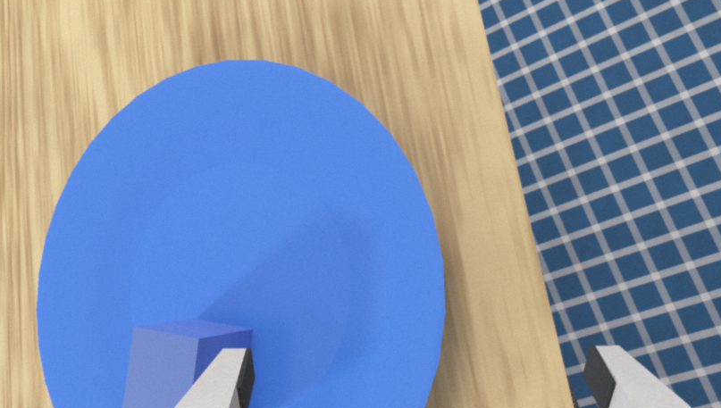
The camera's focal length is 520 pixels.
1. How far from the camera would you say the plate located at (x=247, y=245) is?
294 mm
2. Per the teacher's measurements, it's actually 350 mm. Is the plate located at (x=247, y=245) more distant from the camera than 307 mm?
yes
